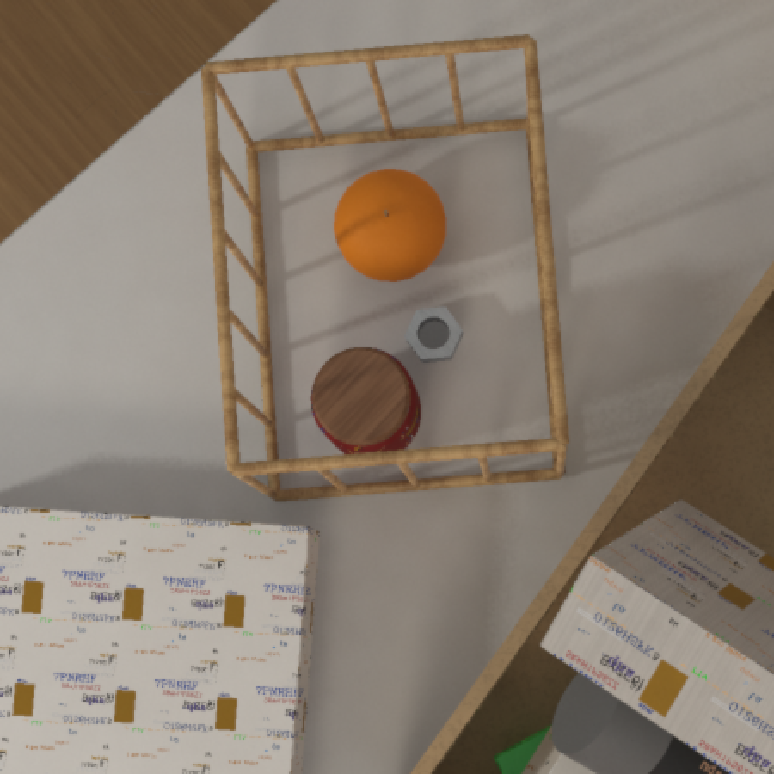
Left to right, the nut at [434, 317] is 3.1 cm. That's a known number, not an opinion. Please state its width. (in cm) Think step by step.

True size = 3.1 cm (from the question)
Answer: 3.1 cm
